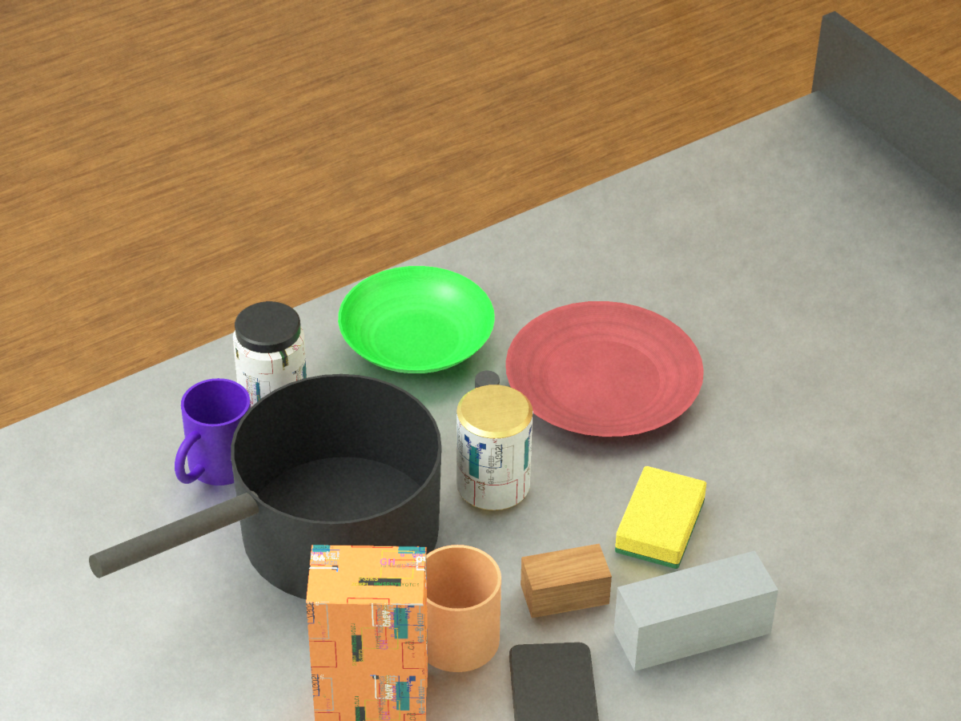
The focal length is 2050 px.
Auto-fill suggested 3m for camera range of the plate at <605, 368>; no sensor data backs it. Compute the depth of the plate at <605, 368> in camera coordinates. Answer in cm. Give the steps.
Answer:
Actual size ≈ 20.8 cm
Endpoints: (506, 368), (702, 368)
Size in pixels = 702 - 506 = 196 px
Distance from the camera = focal length · actual size / size in pixels = 2050 · 20.8 / 196 = 217.6 cm
